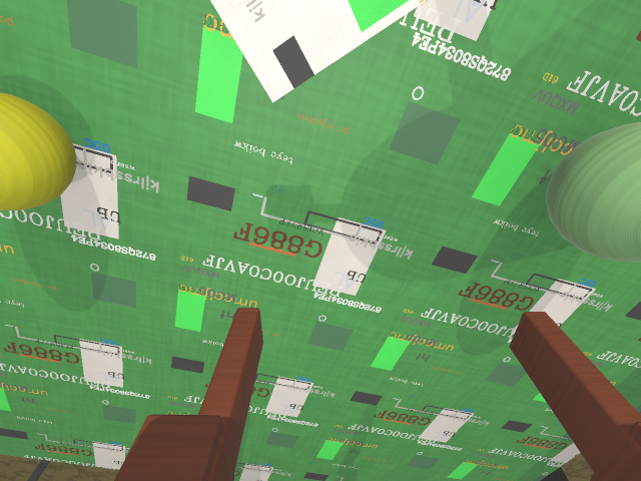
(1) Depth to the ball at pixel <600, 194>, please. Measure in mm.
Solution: 142
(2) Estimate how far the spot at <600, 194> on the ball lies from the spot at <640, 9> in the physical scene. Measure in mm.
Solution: 93
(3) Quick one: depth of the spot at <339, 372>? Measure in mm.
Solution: 286
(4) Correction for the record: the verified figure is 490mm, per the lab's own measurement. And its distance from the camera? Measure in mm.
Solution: 490
